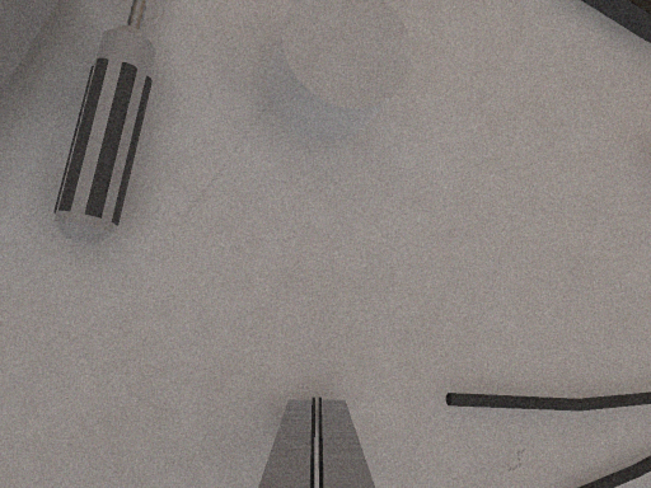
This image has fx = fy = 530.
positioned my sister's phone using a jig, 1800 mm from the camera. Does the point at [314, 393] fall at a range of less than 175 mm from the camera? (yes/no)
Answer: yes
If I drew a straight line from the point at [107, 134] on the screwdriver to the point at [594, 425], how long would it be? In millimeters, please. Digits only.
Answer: 140
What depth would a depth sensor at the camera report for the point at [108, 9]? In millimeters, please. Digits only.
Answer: 125
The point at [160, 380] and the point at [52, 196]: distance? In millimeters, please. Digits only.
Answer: 47
